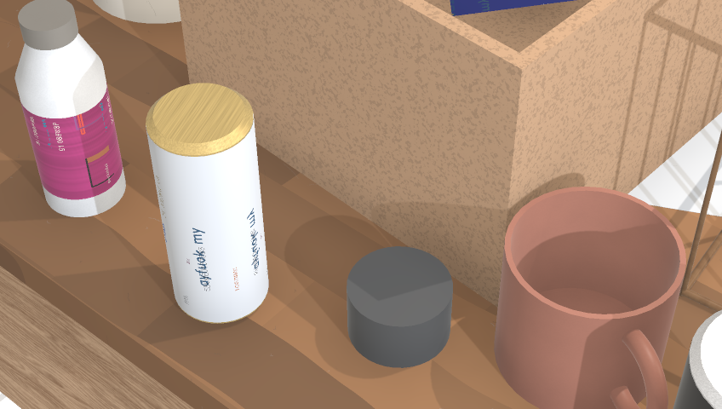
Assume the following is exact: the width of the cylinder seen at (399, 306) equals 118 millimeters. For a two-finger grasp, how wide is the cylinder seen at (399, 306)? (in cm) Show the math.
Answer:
Physical size = 11.8 cm (given)
No estimate is needed, so the answer is 11.8 cm.
